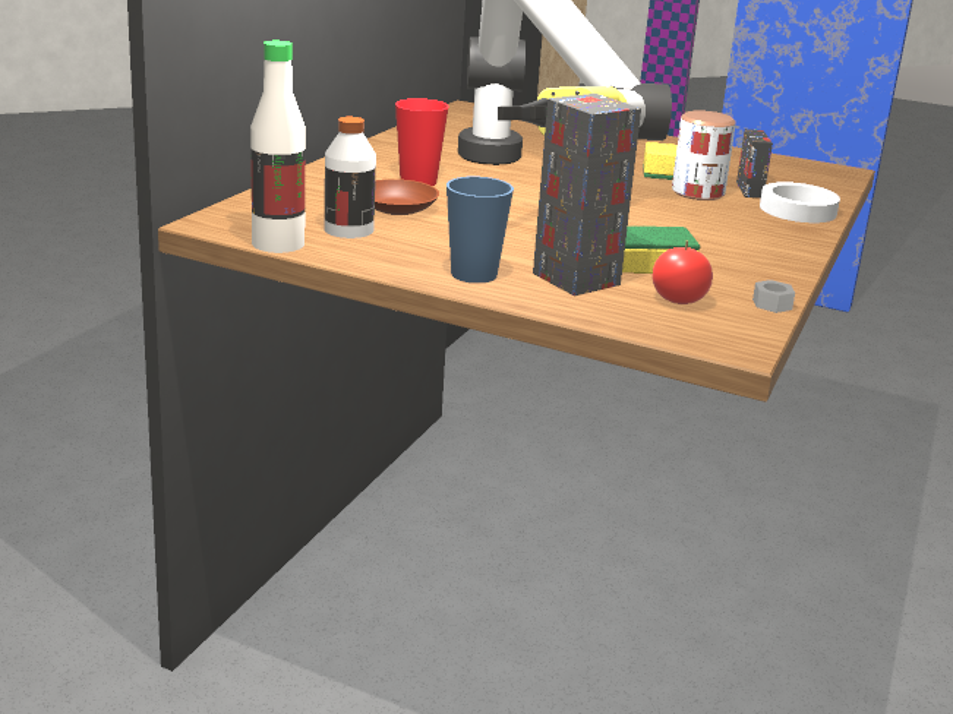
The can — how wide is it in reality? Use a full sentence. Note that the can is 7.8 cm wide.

The can has a width of 7.8 cm.

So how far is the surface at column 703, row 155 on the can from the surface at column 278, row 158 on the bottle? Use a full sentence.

Going straight from the surface at column 703, row 155 on the can to the surface at column 278, row 158 on the bottle covers 66.4 cm.

